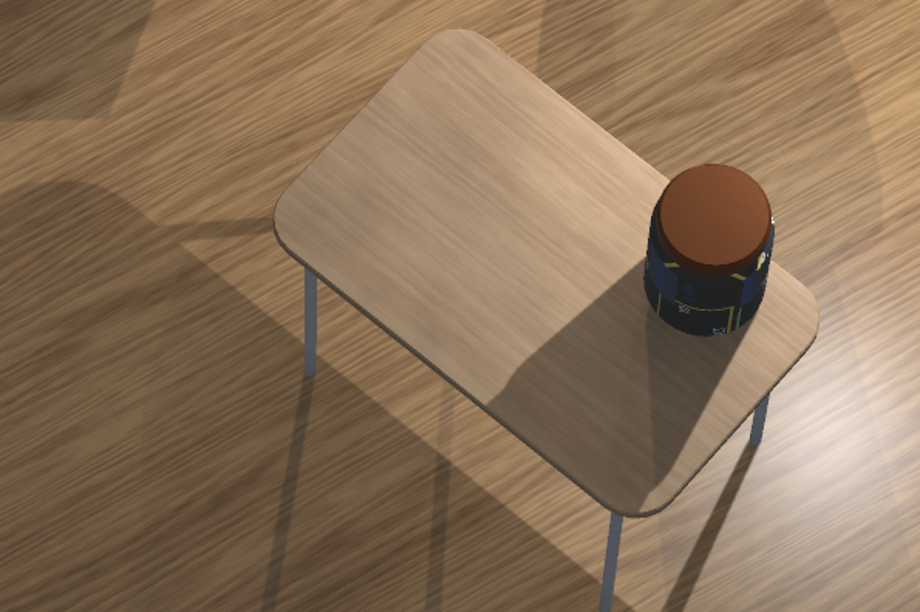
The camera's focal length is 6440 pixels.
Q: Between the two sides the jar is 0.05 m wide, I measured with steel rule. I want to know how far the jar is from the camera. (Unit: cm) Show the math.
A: Real size = 5.0 cm (as stated)
Endpoints: (649, 239), (769, 259)
Apparent size = √((769 − 649)² + (259 − 239)²) = 122 px
Depth = focal length × real size / apparent size = 6440 × 5.0 / 122 = 263.9 cm
